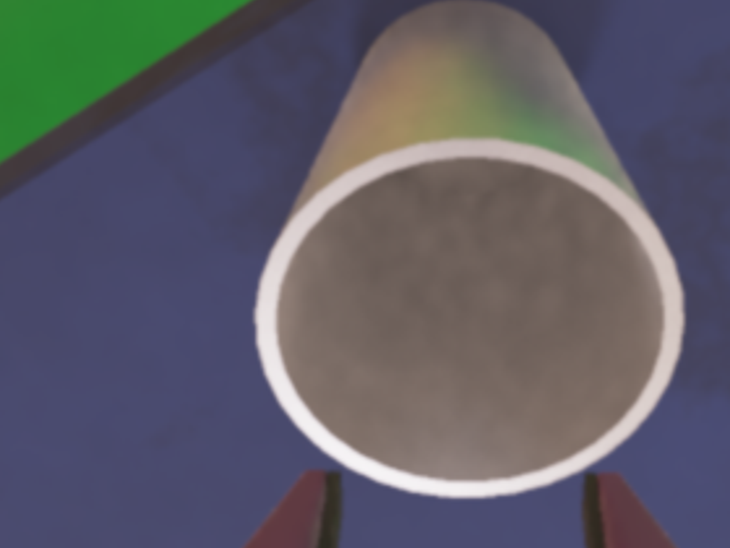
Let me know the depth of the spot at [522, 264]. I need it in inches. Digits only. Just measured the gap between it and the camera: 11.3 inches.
11.3

